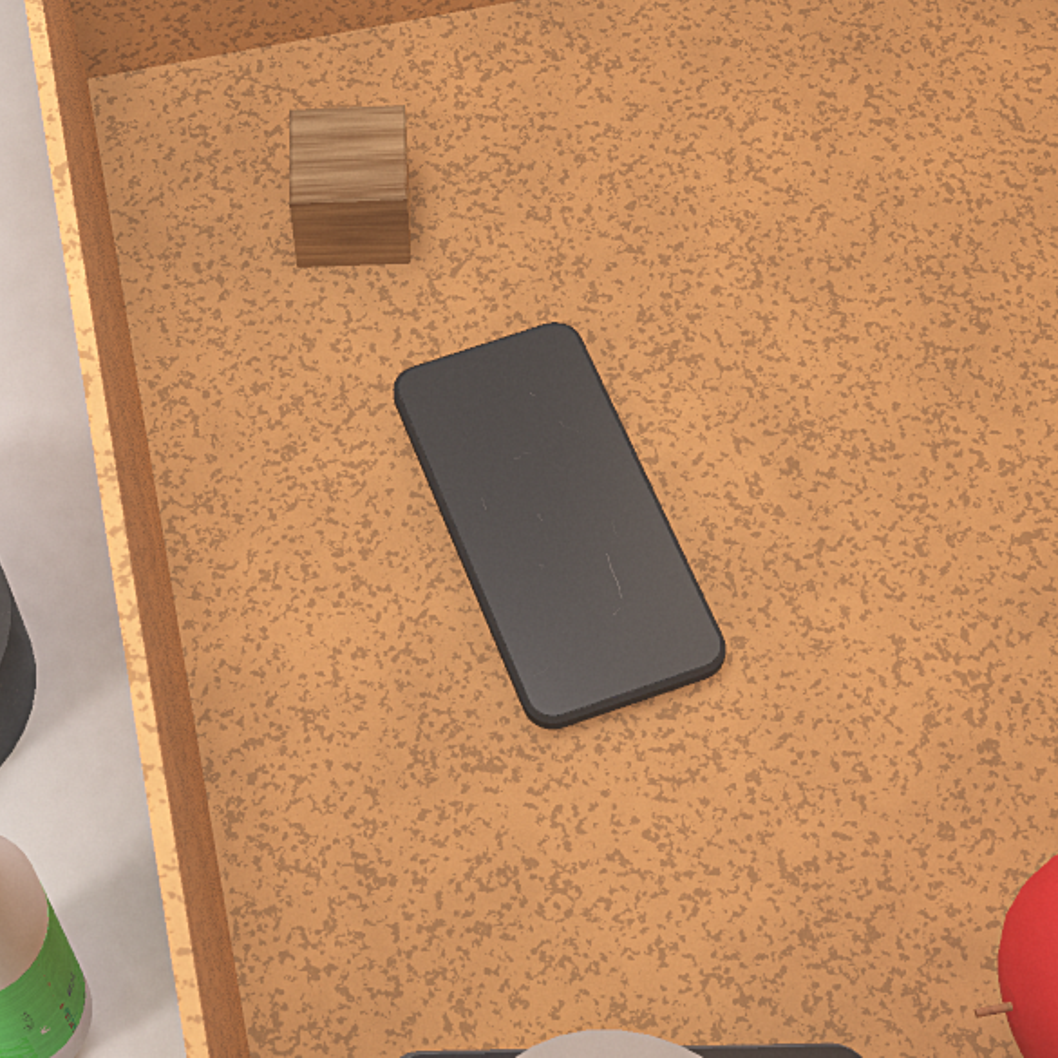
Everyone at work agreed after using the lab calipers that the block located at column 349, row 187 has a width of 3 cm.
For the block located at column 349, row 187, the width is 3 cm.
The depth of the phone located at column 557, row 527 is 59 cm.
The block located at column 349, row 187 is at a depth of 62 cm.
